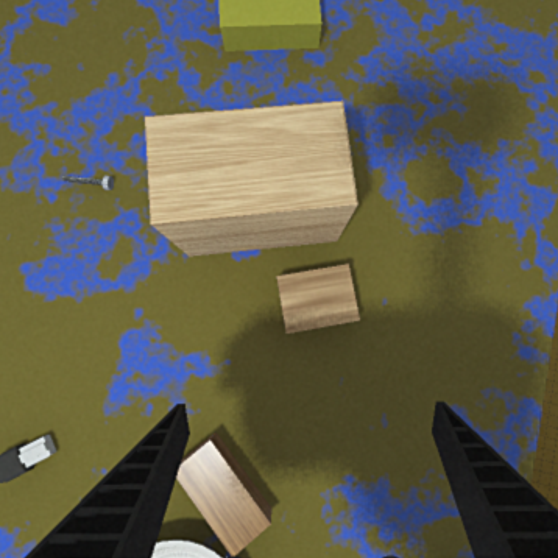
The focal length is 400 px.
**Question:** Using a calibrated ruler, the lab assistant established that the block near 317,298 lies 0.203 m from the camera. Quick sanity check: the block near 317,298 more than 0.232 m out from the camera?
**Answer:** No.

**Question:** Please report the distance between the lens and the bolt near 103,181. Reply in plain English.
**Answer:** 0.222 m from the camera.

